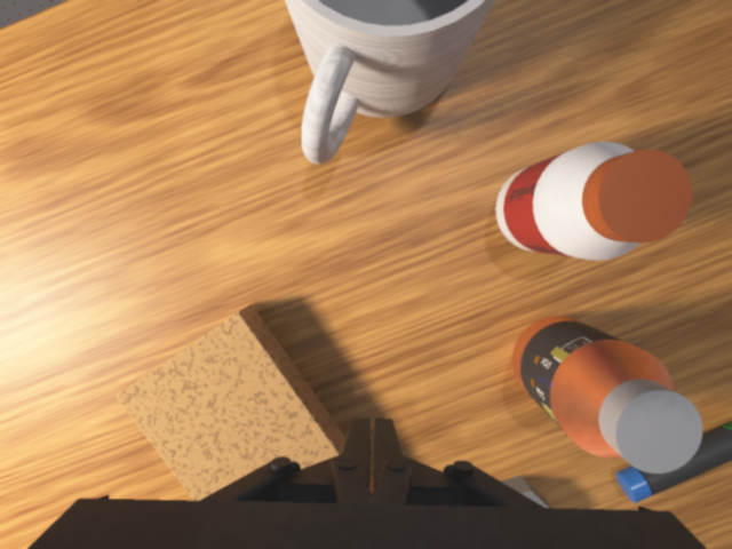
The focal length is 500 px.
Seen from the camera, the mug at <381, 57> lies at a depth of 168 mm.
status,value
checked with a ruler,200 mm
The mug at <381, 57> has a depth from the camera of 200 mm.
